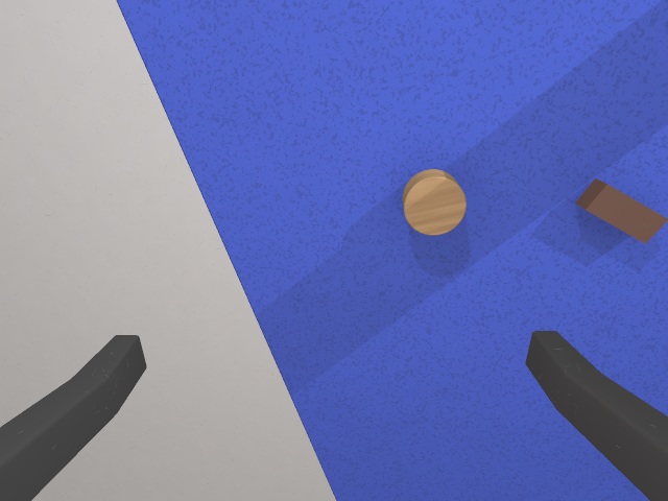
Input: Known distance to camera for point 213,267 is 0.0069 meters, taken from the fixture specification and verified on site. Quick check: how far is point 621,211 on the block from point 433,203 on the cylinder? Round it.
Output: About 0.12 meters
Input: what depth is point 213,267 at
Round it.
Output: That 0.0069 meters doesn't fit this picture. I'd estimate 1.23 meters.
